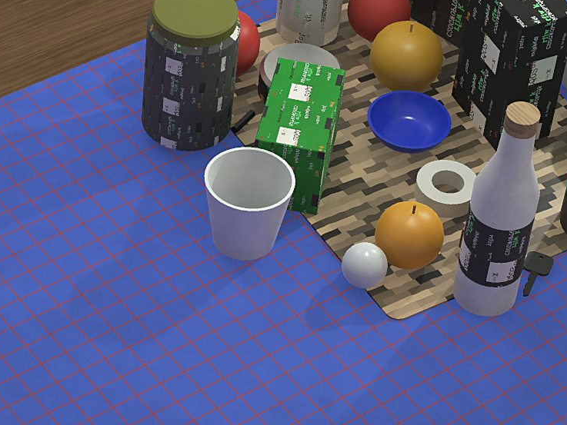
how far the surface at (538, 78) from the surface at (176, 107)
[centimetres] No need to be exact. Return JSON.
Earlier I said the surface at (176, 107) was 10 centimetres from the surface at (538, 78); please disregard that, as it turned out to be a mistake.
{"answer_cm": 35}
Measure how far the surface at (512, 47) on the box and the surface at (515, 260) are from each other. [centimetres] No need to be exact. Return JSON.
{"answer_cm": 23}
